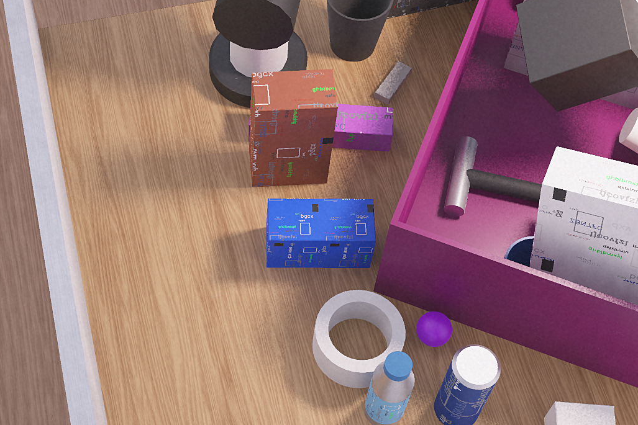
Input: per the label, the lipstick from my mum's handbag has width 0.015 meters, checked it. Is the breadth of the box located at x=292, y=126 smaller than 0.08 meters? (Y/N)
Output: N
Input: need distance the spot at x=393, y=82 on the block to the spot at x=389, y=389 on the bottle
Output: 0.5 meters
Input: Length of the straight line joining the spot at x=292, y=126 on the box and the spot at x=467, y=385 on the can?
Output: 0.38 meters
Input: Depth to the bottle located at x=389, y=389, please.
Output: 1.28 meters
